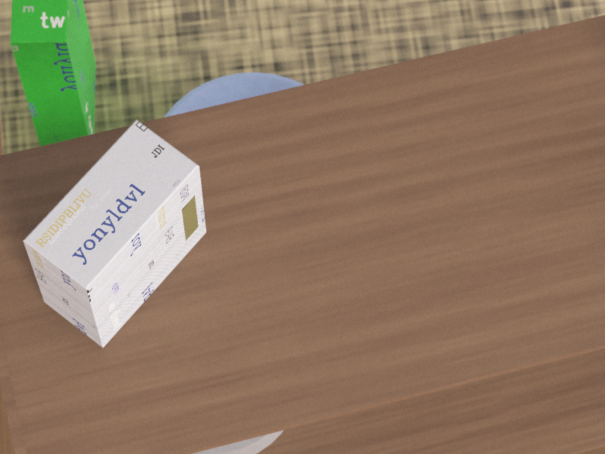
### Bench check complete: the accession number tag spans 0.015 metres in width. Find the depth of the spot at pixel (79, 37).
1.305 metres

